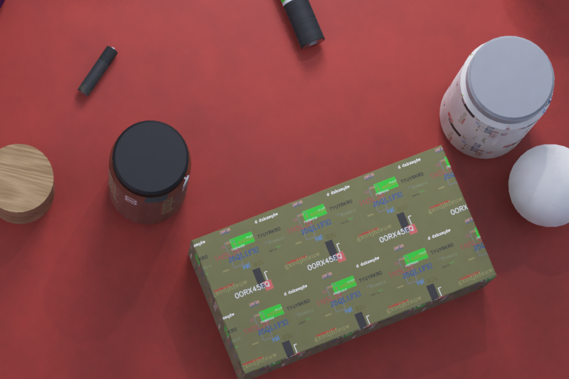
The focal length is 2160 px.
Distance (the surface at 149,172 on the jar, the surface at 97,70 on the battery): 0.15 meters
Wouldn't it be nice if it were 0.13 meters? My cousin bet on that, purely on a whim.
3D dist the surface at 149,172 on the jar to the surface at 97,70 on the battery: 0.15 meters
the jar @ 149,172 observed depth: 1.63 meters
